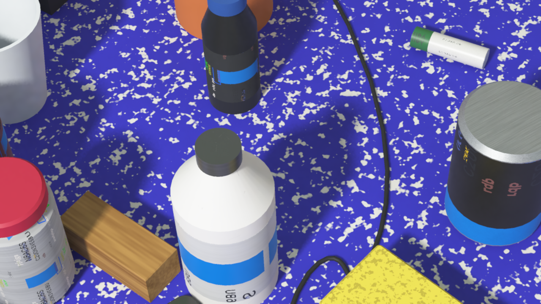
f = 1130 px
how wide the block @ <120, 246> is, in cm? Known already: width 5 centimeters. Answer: 5 centimeters
